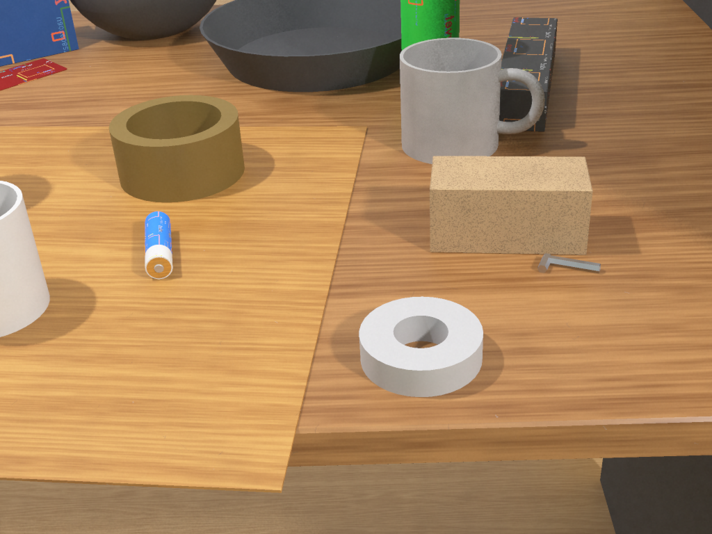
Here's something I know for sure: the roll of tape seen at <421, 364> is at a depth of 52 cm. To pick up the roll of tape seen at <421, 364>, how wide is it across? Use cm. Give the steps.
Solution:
Depth = 52.0 cm (given)
Edges: (360, 346), (482, 346)
Size in the image = 482 − 360 = 122 px
Focal length ≈ 920 px
Physical size = depth × size in the image / focal length = 52.0 × 122 / 920 = 6.9 cm
